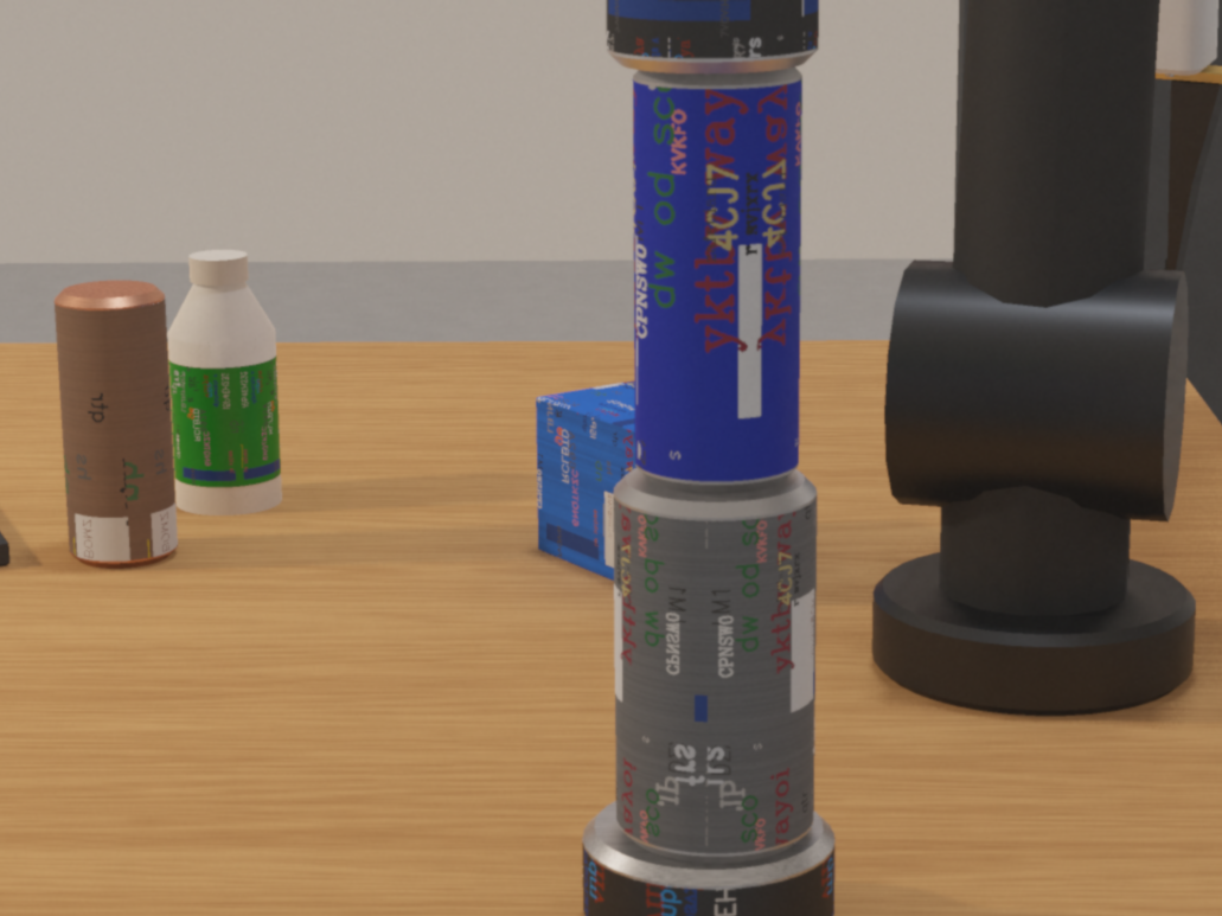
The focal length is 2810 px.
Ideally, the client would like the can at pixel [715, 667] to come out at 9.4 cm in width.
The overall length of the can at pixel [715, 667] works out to 12.2 cm.
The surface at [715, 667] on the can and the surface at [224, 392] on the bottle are 59.7 cm apart.
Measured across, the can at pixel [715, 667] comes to 6.4 cm.
